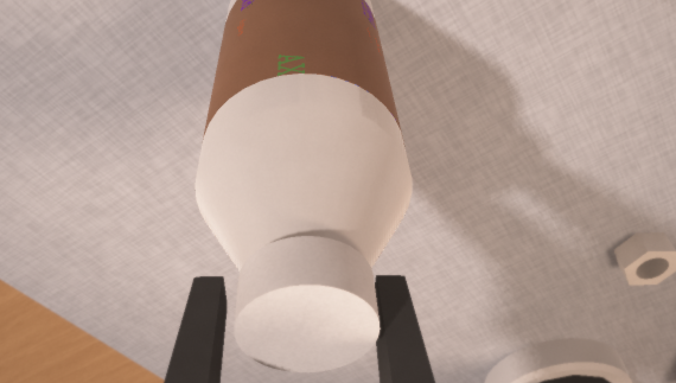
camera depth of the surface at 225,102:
15 cm
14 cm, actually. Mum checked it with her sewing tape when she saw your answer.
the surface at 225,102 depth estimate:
14 cm
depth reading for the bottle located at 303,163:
12 cm
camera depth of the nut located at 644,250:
28 cm
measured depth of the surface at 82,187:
25 cm
